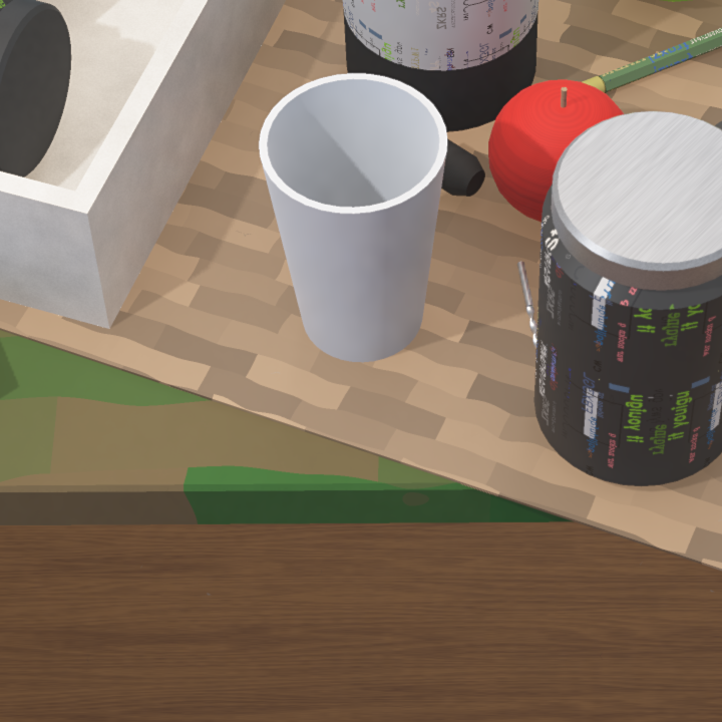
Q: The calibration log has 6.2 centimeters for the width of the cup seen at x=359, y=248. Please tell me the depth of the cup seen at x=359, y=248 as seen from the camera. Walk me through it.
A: True size = 6.2 cm (given)
Endpoints: (281, 236), (439, 196)
Size in pixels = √((439 − 281)² + (236 − 196)²) = 163 px
Focal length ≈ 2370 px
Depth = focal length × true size ÷ size in pixels = 2370 × 6.2 ÷ 163 = 90.1 cm
